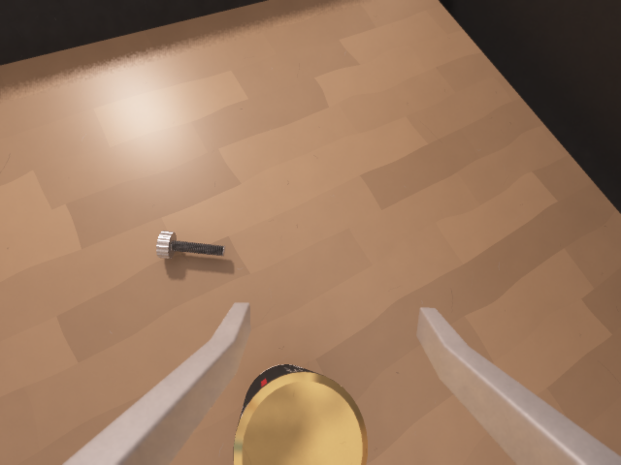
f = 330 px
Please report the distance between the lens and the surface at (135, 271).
288 mm

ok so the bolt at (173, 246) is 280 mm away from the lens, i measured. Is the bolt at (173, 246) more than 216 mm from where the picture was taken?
yes

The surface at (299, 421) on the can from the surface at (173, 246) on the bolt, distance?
184 mm

